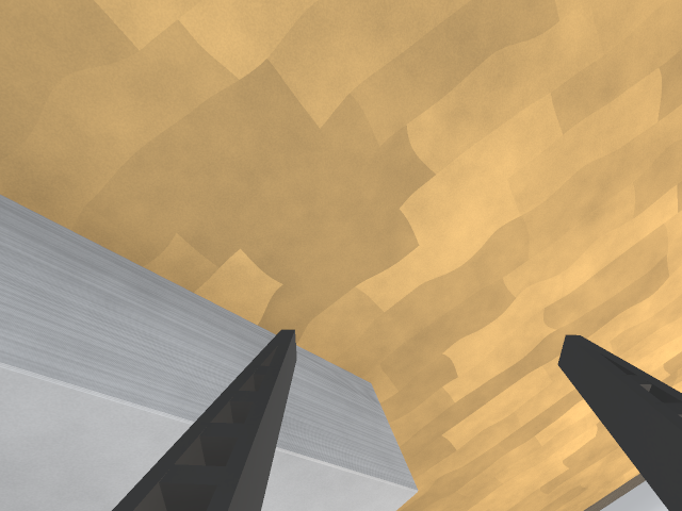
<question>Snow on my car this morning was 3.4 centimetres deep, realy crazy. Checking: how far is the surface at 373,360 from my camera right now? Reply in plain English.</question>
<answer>The camera is separated from the surface at 373,360 by 24.4 centimetres.</answer>
